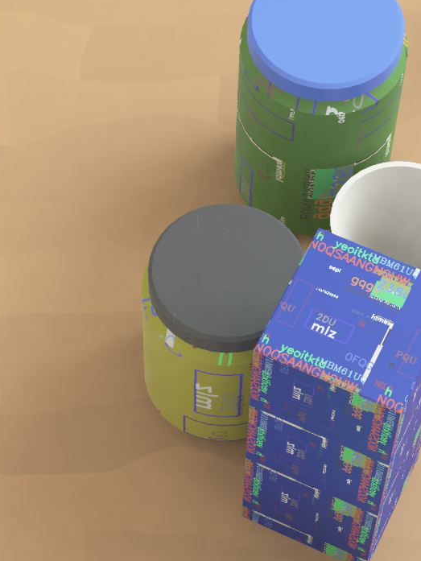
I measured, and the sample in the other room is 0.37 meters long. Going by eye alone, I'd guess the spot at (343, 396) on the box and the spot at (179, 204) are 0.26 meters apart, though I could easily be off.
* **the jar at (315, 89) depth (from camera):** 0.99 meters
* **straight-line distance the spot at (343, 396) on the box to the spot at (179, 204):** 0.29 meters
